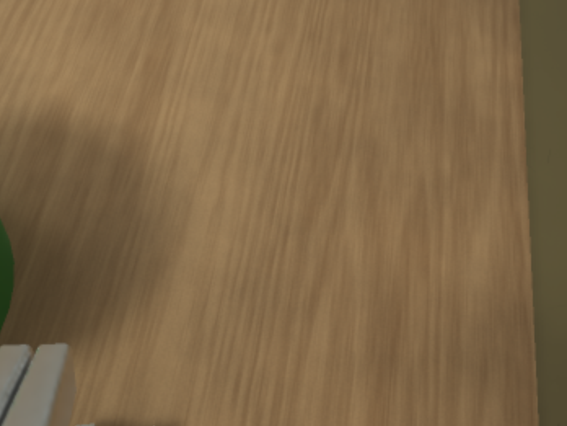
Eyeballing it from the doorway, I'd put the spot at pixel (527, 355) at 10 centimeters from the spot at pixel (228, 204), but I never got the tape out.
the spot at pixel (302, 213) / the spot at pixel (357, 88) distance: 7 centimeters
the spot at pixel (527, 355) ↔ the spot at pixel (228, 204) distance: 11 centimeters
